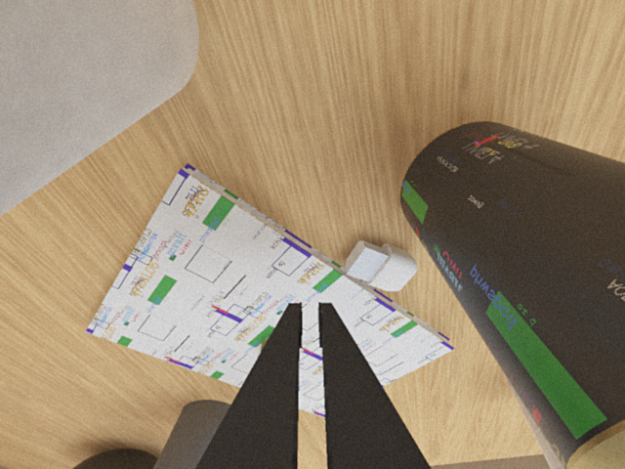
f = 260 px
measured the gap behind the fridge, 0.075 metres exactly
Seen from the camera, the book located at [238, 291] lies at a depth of 0.175 metres.
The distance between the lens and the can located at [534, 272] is 0.062 metres.
